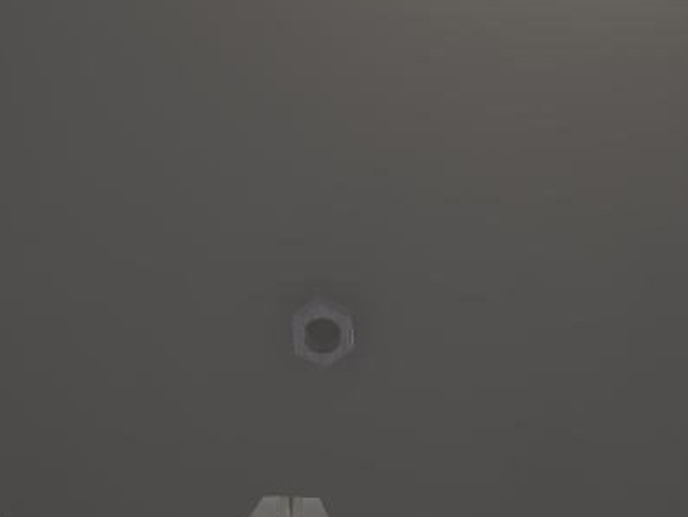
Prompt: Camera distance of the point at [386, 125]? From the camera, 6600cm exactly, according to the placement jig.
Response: It looks closer to 23cm, so I'd double-check that 6600cm.

